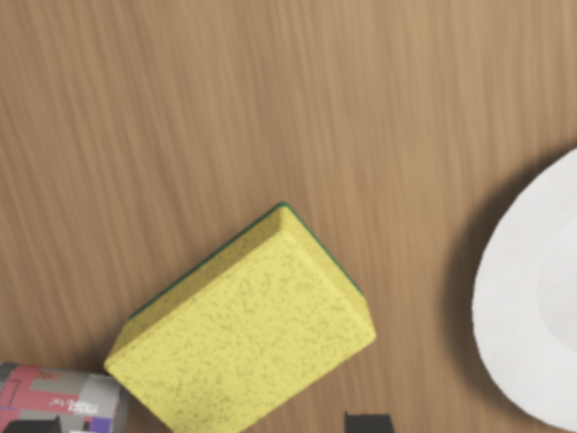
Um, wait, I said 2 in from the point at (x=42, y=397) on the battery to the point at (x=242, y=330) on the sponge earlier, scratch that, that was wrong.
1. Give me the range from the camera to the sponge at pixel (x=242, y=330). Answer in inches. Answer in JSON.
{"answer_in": 8}
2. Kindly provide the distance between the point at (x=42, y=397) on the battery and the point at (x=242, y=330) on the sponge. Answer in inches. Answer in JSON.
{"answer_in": 4}
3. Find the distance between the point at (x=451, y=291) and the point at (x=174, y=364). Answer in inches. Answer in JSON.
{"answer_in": 5}
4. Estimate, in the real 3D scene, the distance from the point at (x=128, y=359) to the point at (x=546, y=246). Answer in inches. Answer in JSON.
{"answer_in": 7}
